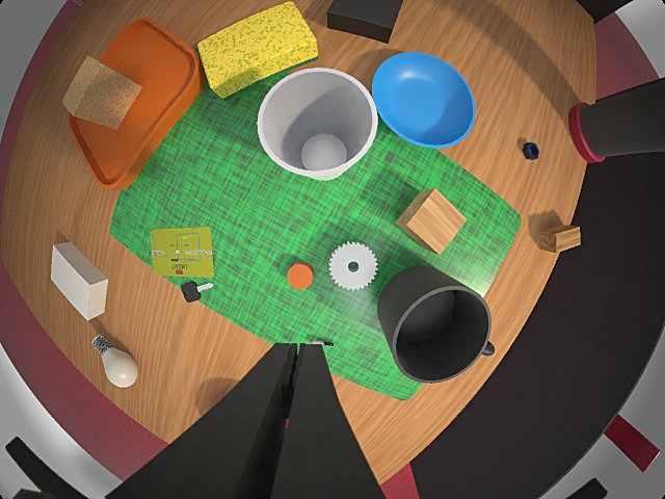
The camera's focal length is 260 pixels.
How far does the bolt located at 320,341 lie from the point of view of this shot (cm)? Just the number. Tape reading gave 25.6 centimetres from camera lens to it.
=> 25.6
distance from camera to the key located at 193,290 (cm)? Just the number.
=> 25.3
